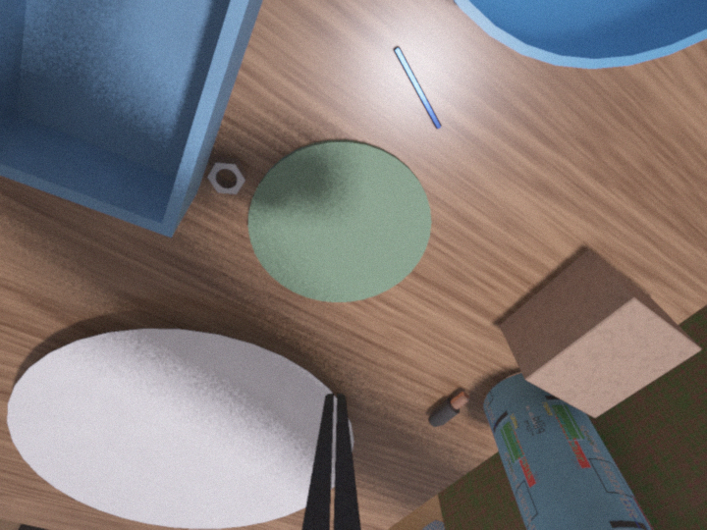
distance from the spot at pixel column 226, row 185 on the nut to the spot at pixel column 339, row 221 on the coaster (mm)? 62 mm
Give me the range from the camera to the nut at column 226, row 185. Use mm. 223 mm
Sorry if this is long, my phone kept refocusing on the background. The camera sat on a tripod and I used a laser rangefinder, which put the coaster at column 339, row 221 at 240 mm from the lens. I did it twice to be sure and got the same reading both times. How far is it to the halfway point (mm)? 120 mm
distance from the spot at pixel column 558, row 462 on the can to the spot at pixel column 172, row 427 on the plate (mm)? 273 mm
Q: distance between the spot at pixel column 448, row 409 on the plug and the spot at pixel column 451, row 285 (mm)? 111 mm
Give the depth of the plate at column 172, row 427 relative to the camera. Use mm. 334 mm
